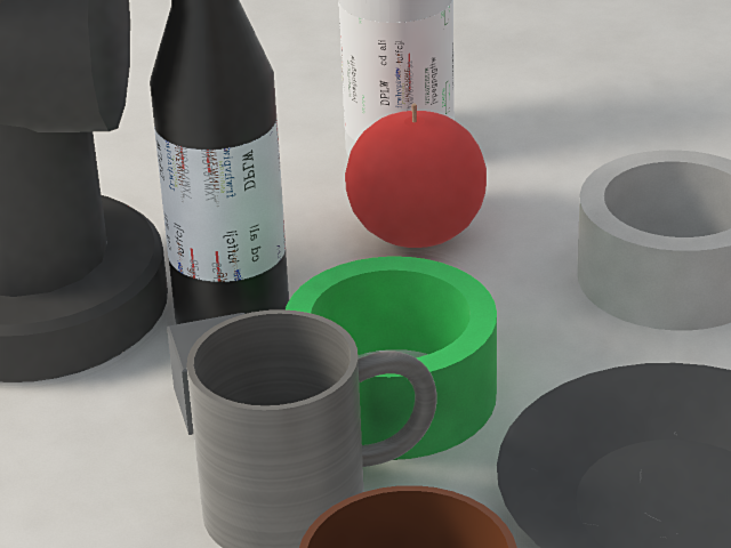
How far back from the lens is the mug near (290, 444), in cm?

79.4 centimetres

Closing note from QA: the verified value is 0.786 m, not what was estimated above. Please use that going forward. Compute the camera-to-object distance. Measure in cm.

78.6 centimetres

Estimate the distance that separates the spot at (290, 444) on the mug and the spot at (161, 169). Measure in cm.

19.3 centimetres

